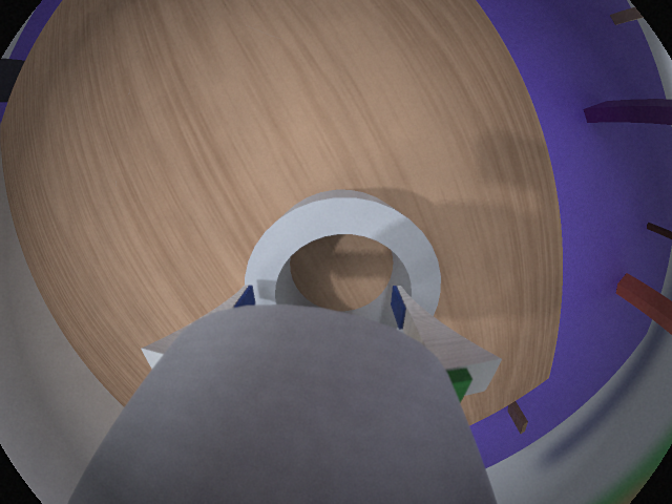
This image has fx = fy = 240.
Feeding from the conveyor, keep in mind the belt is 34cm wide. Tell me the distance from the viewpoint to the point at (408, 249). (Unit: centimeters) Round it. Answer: 12cm
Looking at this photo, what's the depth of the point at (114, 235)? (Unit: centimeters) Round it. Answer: 16cm
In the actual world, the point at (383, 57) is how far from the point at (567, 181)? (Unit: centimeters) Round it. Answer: 139cm
